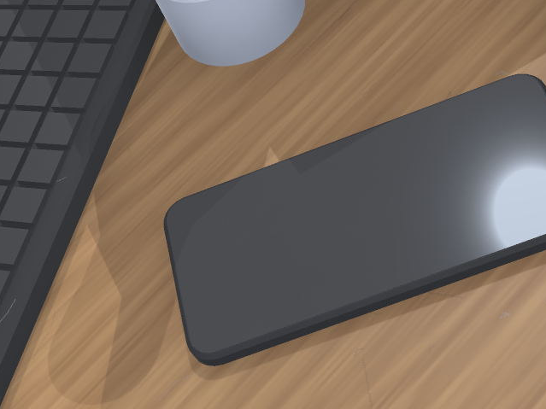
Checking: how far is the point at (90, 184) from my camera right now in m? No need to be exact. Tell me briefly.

The point at (90, 184) sits about 0.47 meters away.

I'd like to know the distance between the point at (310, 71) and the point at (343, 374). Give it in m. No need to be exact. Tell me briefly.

It's about 0.14 meters.

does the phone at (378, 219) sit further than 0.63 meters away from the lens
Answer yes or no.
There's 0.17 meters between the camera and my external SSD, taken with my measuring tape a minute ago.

no

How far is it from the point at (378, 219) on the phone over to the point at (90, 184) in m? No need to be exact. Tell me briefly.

~0.13 meters

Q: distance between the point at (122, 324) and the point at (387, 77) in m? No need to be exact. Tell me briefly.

Close to 0.14 meters.

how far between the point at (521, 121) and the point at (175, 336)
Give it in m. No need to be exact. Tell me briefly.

Approximately 0.15 meters.

